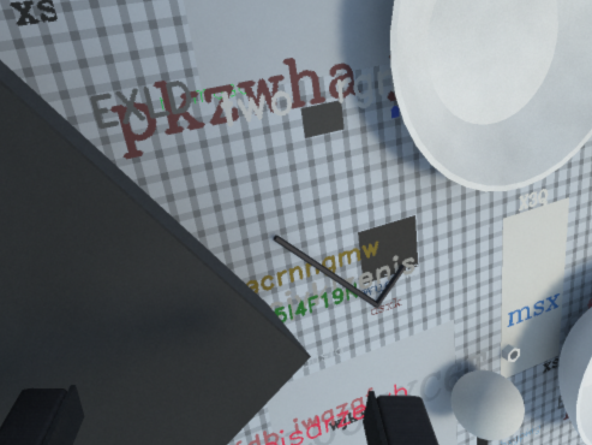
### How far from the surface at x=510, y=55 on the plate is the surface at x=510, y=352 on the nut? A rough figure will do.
Around 18 cm.

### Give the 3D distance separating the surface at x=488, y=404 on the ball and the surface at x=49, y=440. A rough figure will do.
Around 24 cm.

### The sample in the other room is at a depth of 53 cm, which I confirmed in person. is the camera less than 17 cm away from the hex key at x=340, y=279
No.

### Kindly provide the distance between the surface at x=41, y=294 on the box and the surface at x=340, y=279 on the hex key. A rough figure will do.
Around 14 cm.

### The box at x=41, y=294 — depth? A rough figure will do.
Around 13 cm.

